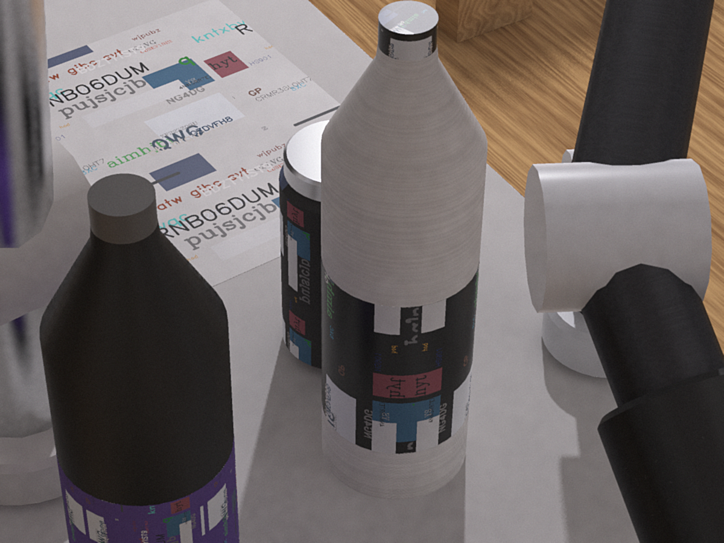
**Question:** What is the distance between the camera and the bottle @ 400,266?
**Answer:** 96.3 cm

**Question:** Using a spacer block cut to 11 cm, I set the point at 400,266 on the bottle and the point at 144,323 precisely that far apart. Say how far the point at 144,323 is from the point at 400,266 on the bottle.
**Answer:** 11 cm

